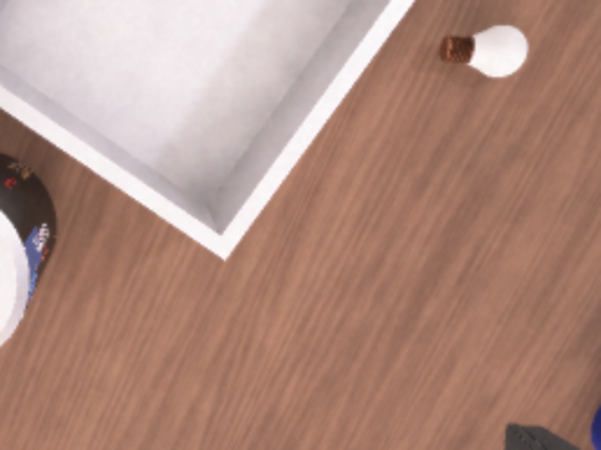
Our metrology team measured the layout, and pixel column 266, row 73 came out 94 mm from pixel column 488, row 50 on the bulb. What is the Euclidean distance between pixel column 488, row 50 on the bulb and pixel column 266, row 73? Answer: I'll go with the given 94 mm.
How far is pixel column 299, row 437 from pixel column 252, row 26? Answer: 202 mm
